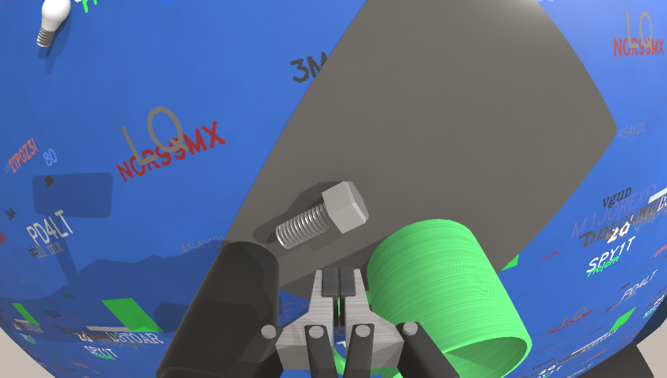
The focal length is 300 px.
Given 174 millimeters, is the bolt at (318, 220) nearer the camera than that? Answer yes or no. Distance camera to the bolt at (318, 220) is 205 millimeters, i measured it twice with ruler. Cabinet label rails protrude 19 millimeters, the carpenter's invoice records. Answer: No
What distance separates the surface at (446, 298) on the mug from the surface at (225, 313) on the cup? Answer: About 139 millimeters
